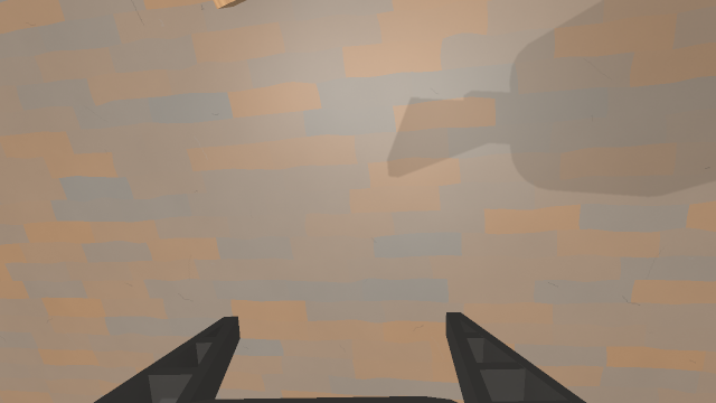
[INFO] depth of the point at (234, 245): 30.2 centimeters.
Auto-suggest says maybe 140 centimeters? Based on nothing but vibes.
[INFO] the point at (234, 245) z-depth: 30.2 centimeters.
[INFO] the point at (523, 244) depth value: 26.6 centimeters.
